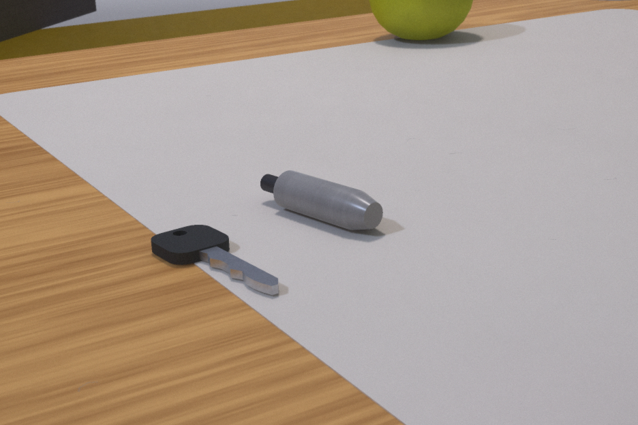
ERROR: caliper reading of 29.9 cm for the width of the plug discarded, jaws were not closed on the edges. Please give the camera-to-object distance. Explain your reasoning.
True size ≈ 1.2 cm
Edge pixels: (315, 218), (327, 180)
Size in the image = sqrt((327 - 315)^2 + (218 - 180)^2) = 40 px
Focal length ≈ 1010 px
Depth = focal length * true size / size in the image = 1010 * 1.2 / 40 = 30.3 cm
